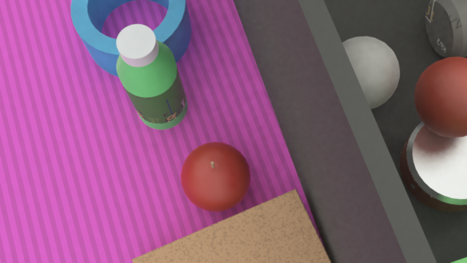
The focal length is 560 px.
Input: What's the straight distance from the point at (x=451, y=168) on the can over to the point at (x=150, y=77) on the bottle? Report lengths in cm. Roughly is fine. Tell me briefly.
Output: roughly 26cm
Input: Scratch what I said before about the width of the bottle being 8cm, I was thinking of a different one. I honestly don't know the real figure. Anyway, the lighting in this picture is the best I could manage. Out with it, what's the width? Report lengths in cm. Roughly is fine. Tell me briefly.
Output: It's about 5cm across.
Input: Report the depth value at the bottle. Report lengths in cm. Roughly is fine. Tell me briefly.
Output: That's 44cm.
